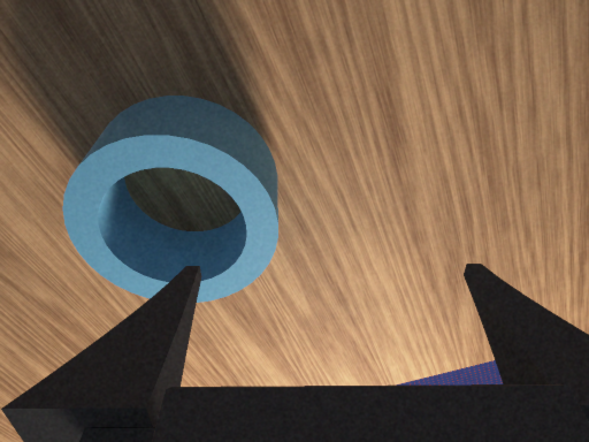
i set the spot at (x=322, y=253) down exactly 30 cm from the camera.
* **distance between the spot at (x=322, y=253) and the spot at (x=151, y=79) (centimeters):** 15.2
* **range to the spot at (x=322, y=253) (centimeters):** 30
